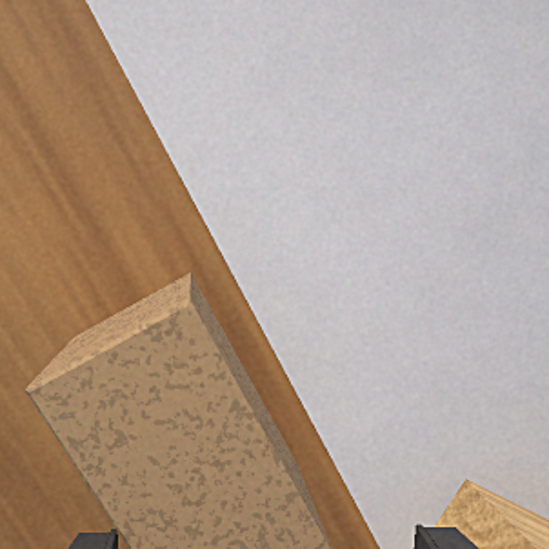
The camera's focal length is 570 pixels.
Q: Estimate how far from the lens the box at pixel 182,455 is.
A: 103 mm, roughly.
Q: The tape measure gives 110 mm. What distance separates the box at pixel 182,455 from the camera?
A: 110 mm, going by the figure you gave.
